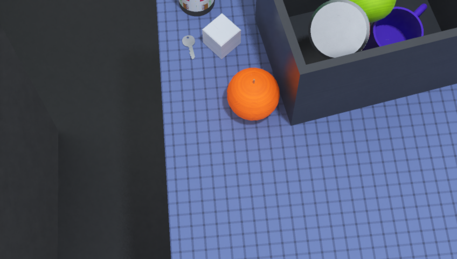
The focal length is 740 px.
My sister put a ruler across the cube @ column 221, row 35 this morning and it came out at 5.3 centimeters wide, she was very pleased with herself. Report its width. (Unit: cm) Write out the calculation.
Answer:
Real size ≈ 5.3 cm (given)
No estimate is needed, so the answer is 5.3 cm.
